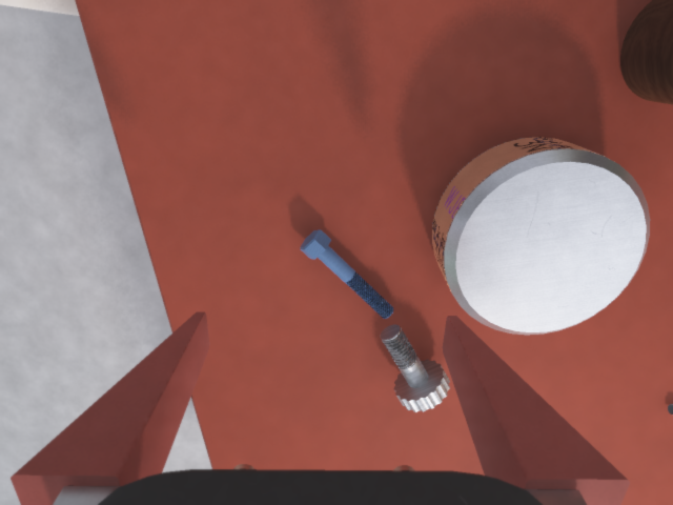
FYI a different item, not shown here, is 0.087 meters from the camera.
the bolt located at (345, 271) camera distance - 0.216 meters
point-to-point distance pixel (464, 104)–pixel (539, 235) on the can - 0.065 meters
